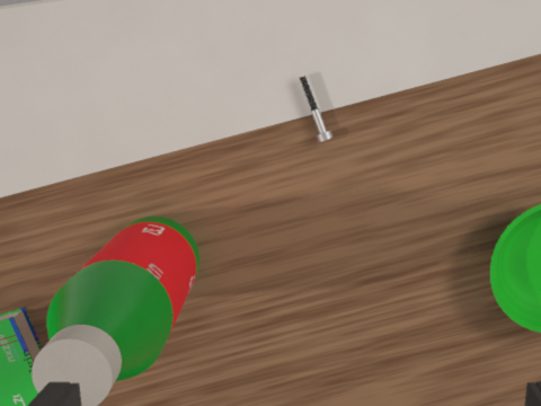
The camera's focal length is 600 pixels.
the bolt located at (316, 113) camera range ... 344mm
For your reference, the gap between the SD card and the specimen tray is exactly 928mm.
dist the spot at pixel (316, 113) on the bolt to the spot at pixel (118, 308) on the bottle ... 158mm
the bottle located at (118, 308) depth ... 255mm
